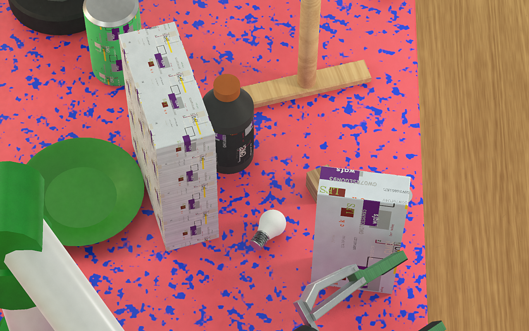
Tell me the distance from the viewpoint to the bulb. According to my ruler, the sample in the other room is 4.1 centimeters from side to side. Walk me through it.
Physical size ~ 2.4 cm
Edge pixels: (259, 221), (273, 237)
Size in pixels = sqrt((273 - 259)**2 + (237 - 221)**2) = 21 px
Focal length ~ 1360 px
Distance from the camera = focal length * physical size / size in pixels = 1360 * 2.4 / 21 = 155.4 cm
